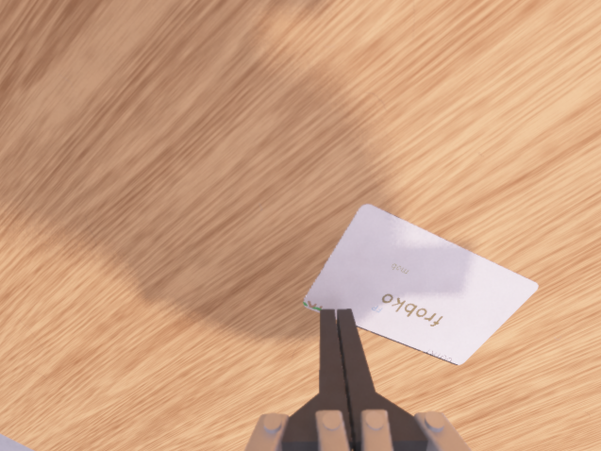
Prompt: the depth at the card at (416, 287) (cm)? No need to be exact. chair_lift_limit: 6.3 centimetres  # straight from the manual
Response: 13 centimetres.

